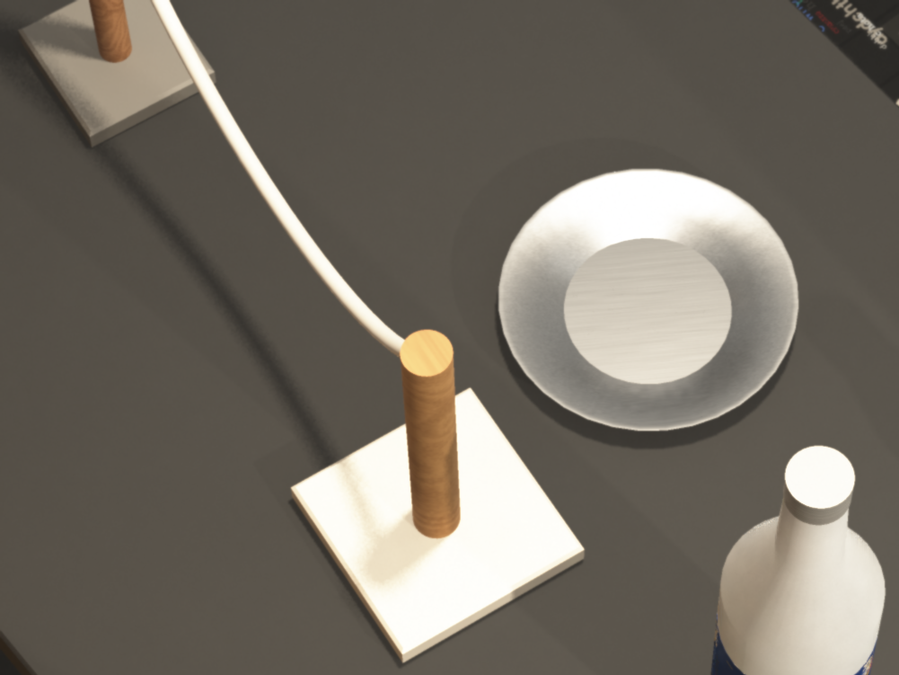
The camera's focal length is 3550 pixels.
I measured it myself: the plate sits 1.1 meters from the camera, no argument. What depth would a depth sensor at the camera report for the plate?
1.1 meters.

